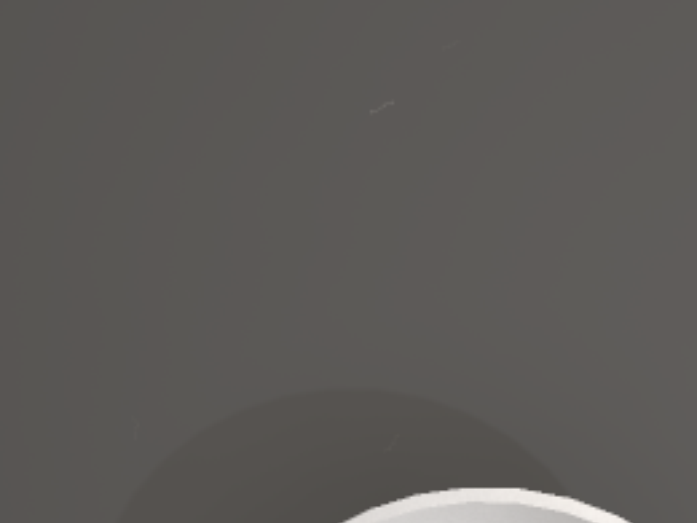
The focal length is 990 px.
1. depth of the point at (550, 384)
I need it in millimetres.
223 mm
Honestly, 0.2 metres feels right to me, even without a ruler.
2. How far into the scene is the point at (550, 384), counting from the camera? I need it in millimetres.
223 mm
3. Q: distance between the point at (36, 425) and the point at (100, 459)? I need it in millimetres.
17 mm
